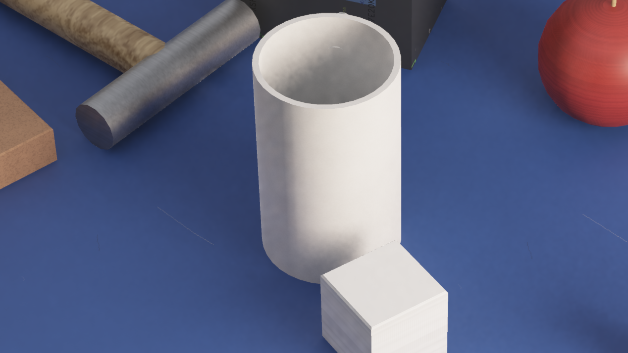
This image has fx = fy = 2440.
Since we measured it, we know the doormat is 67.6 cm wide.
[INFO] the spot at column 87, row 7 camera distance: 128 cm
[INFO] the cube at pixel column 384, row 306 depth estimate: 109.3 cm
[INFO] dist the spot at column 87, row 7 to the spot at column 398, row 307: 28.6 cm
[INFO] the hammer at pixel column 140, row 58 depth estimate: 125.4 cm
